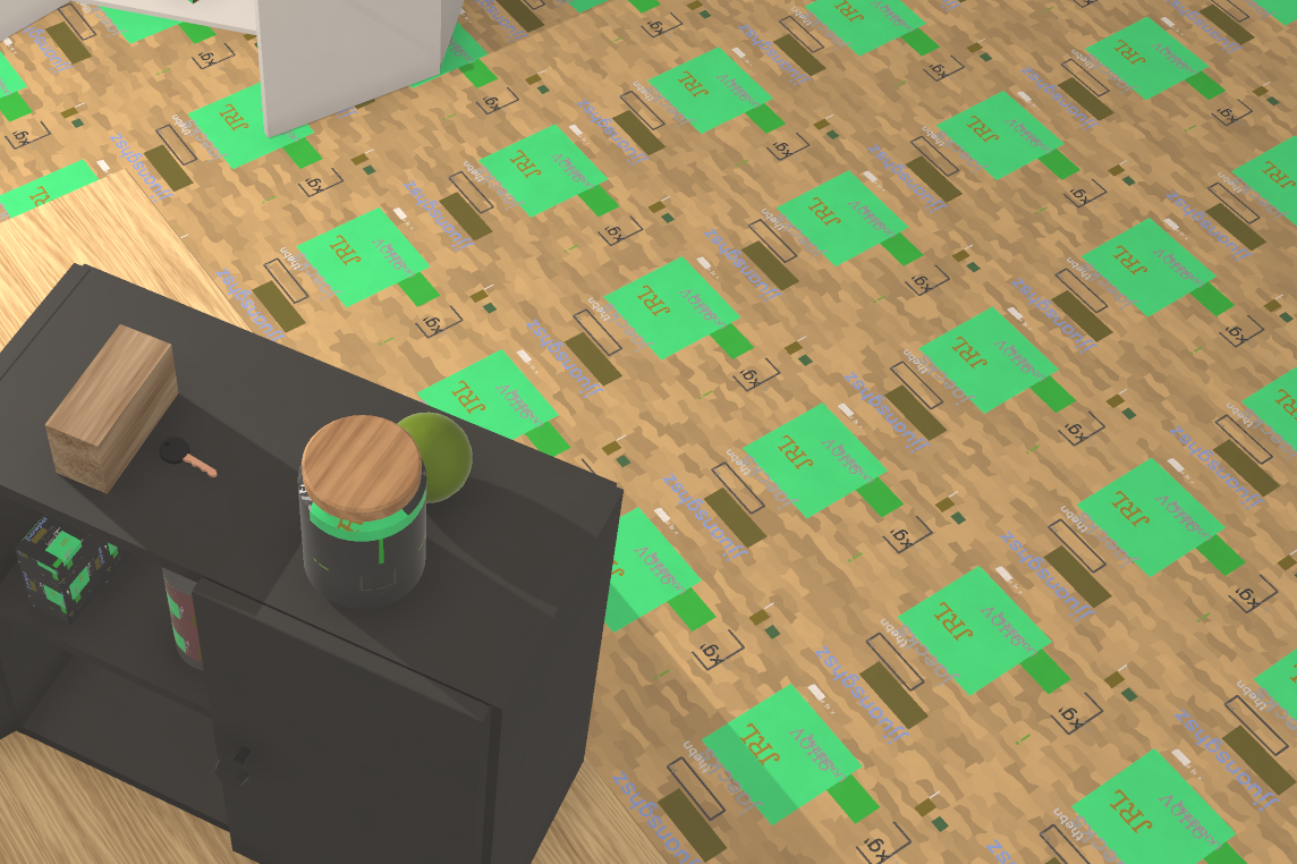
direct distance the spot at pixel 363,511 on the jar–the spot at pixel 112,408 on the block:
24 cm.
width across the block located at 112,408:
7 cm.
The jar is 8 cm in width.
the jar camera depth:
129 cm.
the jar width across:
8 cm.
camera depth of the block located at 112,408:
141 cm.
